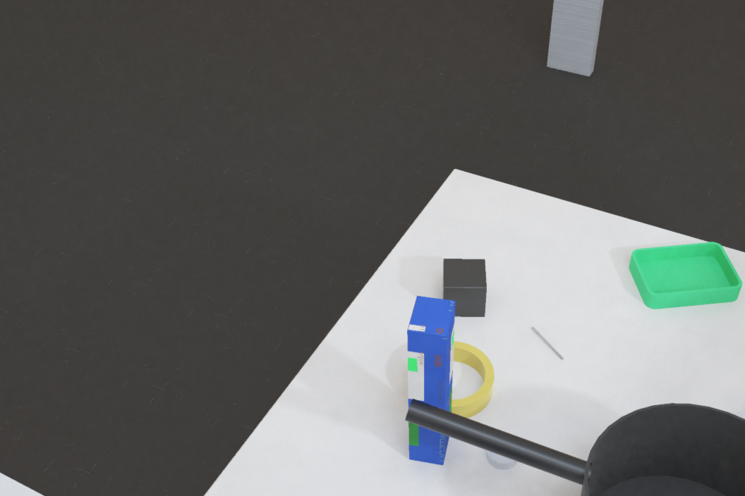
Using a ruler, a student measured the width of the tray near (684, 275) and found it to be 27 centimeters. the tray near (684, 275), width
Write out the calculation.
Real span = 27.0 cm (given)
Answer: 27.0 cm
